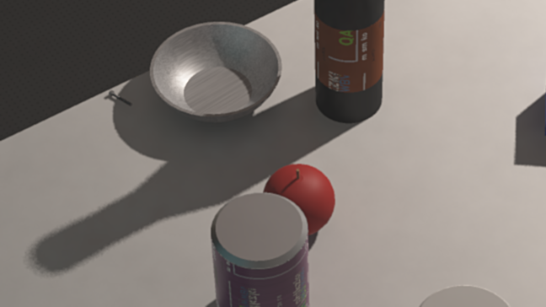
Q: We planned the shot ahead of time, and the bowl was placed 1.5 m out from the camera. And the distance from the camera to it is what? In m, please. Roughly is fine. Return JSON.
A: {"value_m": 1.5}
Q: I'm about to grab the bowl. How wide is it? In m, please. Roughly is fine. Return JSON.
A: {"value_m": 0.1}
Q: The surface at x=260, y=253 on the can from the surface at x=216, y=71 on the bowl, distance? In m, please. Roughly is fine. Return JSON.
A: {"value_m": 0.3}
